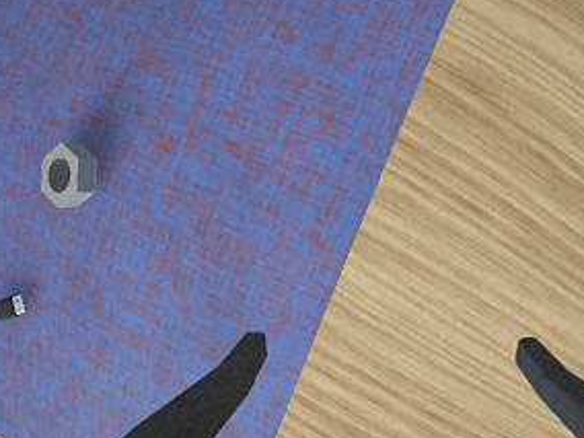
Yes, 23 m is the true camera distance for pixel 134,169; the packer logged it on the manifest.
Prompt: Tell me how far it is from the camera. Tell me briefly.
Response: About 23 centimetres, going by the photo. Is 23 m a typo?

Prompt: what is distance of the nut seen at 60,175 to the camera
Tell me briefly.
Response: The depth is 24 centimetres.

